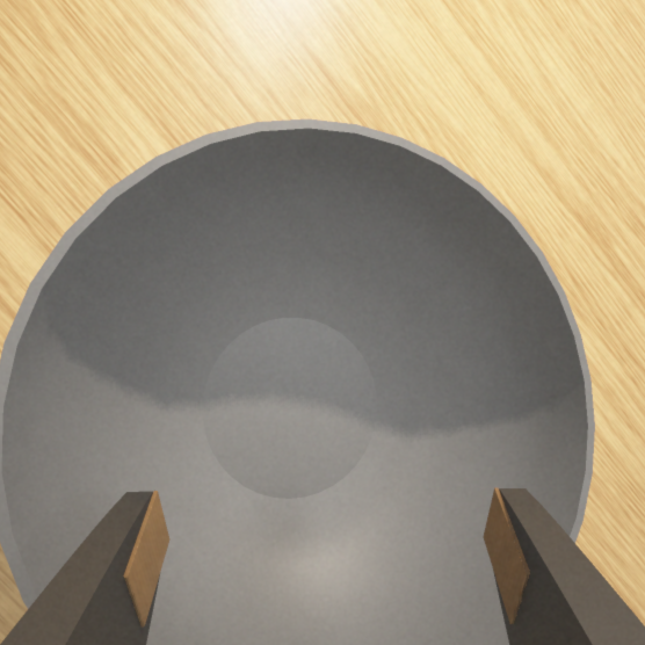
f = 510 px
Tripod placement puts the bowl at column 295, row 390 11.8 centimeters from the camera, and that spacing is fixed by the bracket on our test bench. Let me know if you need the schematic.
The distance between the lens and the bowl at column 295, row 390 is 11.8 centimeters.
